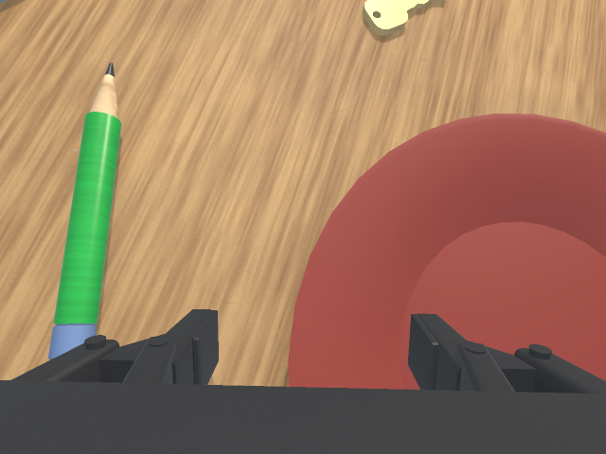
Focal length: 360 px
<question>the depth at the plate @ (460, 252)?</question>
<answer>About 14.2 cm</answer>
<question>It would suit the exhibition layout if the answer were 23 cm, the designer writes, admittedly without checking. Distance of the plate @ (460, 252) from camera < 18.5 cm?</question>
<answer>Yes</answer>
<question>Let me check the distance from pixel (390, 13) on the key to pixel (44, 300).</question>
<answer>About 18.6 cm</answer>
